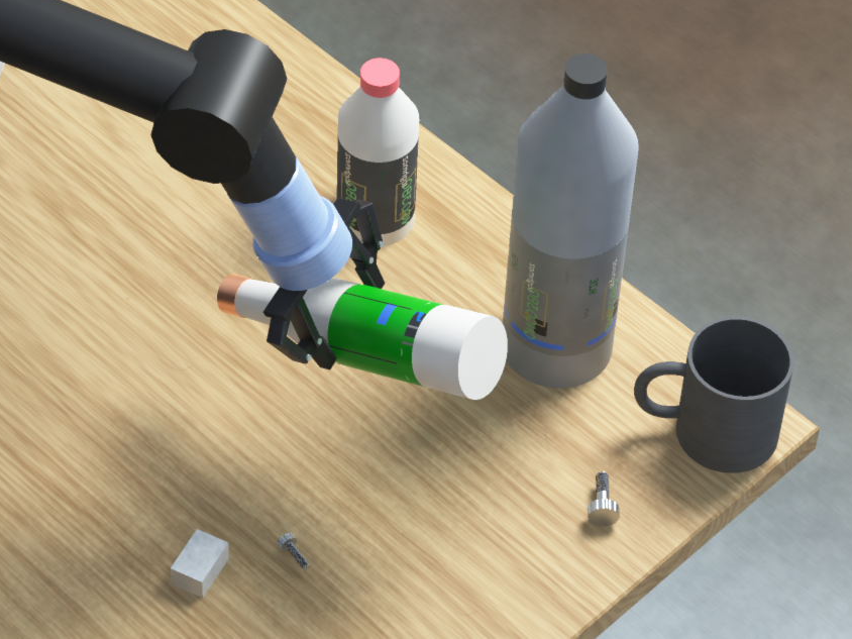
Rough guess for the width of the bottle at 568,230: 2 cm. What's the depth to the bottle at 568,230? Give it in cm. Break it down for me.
True size ≈ 8.6 cm
Opposite edges: (511, 214), (628, 227)
Apparent size = sqrt((628 - 511)^2 + (227 - 214)^2) = 118 px
Focal length ≈ 2890 px
Distance from the camera = focal length * true size / apparent size = 2890 * 8.6 / 118 = 210.6 cm
